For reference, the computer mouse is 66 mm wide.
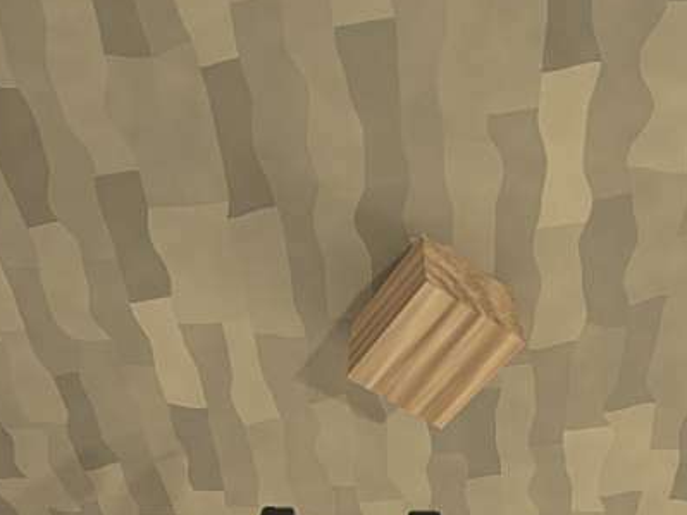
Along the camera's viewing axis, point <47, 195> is 222 mm out.
